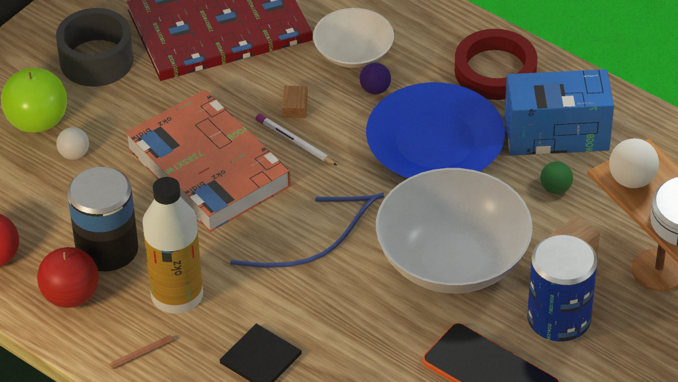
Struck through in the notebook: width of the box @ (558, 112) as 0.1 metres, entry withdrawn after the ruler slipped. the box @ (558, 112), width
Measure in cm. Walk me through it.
Distance from the camera ≈ 282.3 cm
Endpoints: (505, 115), (613, 109)
Apparent size = √((613 − 505)² + (115 − 109)²) = 108 px
Focal length ≈ 2320 px
Physical size = distance from the camera × apparent size ÷ focal length = 282.3 × 108 ÷ 2320 = 13.1 cm
